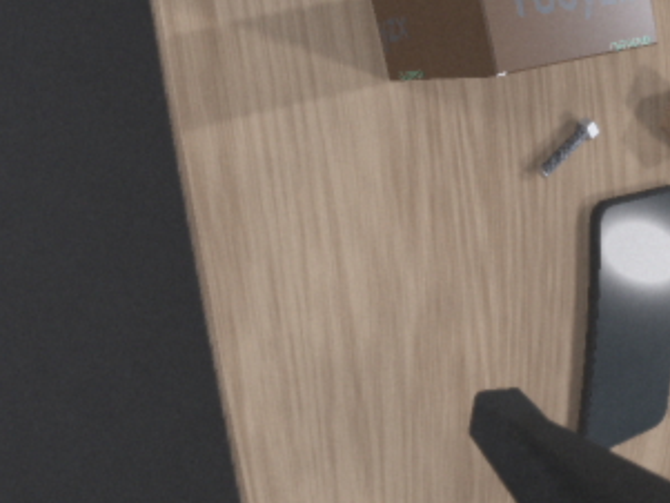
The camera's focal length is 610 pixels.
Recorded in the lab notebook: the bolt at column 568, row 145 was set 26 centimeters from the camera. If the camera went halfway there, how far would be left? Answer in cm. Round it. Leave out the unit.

13

